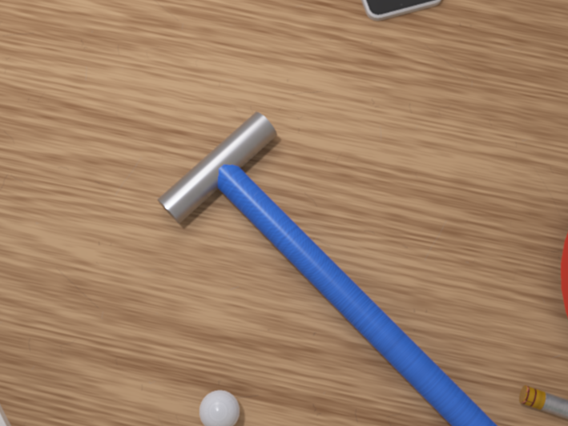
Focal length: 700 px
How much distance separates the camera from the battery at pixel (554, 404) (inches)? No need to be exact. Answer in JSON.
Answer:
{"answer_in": 21}
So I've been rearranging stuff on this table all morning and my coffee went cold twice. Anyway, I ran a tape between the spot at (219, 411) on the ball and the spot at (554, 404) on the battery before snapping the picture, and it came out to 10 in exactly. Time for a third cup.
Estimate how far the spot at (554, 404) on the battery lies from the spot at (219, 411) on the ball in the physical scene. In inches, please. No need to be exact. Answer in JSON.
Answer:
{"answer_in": 10}
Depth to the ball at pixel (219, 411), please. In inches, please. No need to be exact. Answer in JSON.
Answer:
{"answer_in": 20}
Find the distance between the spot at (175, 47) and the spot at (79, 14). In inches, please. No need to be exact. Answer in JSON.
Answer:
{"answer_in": 4}
